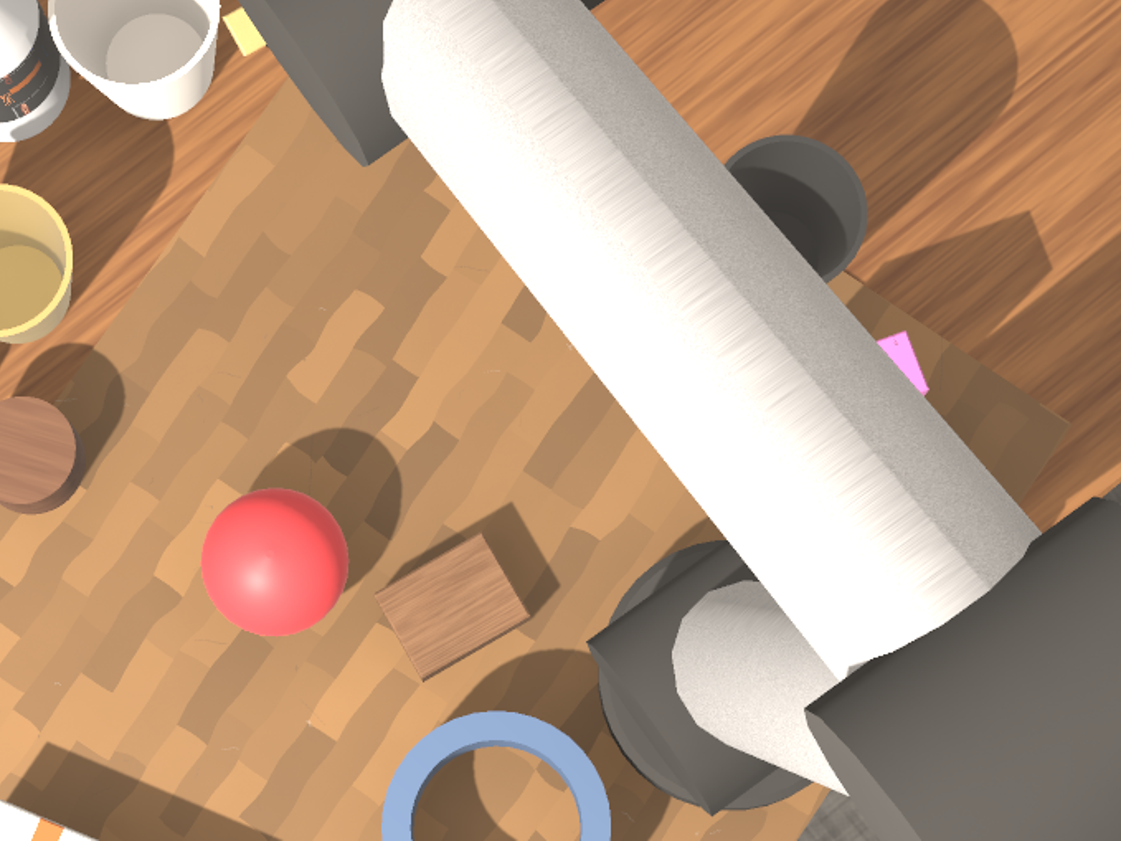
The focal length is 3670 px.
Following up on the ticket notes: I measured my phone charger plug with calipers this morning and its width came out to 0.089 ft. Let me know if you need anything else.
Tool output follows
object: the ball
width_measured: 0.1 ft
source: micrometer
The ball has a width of 0.1 ft.
